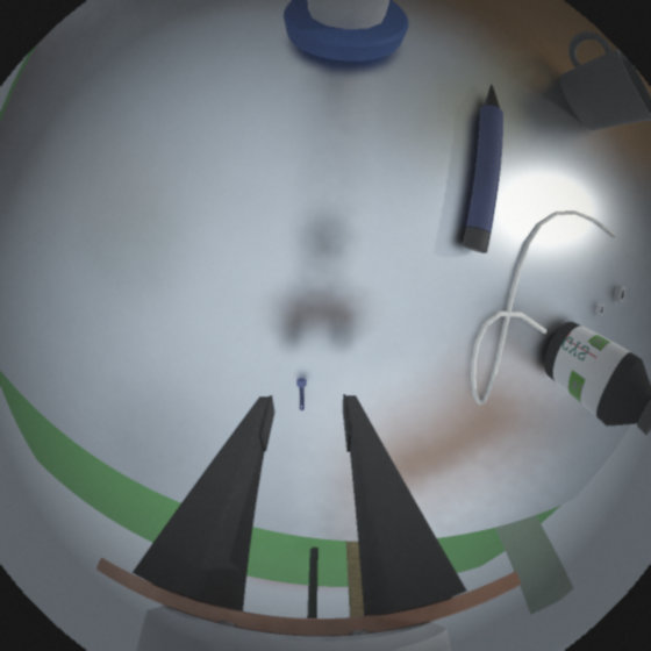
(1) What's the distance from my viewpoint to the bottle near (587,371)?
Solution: Approximately 4.8 in.
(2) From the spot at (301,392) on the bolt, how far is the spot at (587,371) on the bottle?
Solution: Approximately 9.5 in.
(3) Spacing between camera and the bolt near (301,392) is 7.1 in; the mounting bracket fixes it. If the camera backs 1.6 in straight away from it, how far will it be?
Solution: 8.7 in.
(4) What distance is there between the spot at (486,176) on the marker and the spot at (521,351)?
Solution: Approximately 6 in.
